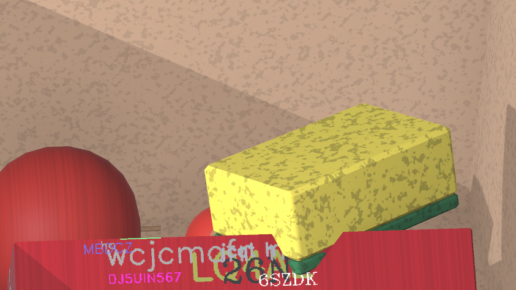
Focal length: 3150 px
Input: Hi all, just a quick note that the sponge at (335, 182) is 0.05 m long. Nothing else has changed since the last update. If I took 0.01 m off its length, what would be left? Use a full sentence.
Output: Going by the figure you gave, it's 0.04 m.
